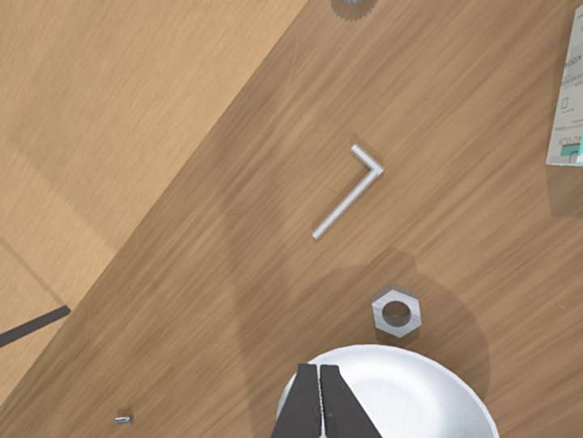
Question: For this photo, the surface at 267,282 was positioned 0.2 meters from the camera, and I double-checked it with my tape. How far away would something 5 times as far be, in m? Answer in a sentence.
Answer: Going by the figure you gave, it's 1 meter.

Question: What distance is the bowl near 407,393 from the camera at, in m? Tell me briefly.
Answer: 0.186 meters.

